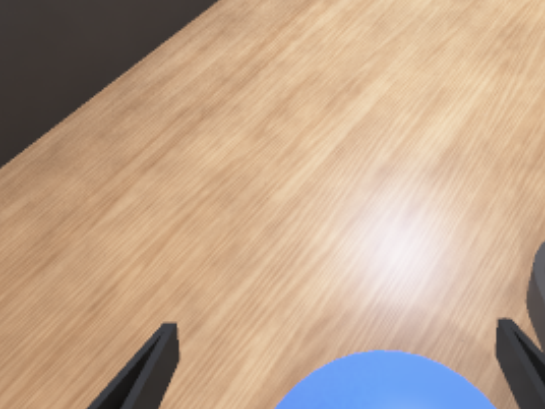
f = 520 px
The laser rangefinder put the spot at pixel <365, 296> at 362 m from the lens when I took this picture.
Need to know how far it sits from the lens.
About 362 millimeters, going by the photo. Is 362 m a typo?
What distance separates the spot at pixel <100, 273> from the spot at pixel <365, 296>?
206 millimeters.
